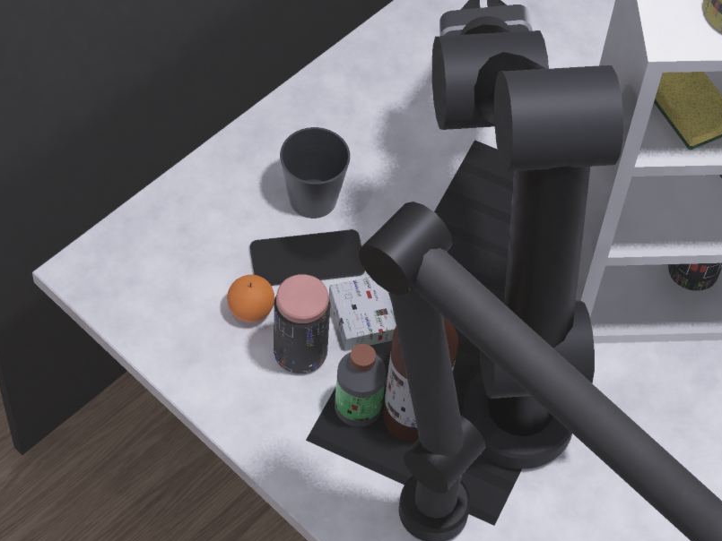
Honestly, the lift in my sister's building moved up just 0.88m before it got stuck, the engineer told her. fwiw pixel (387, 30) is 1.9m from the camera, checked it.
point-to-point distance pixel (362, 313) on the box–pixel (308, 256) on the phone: 0.09m
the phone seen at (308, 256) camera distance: 1.74m
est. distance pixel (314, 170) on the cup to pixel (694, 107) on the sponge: 0.43m
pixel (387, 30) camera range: 1.9m
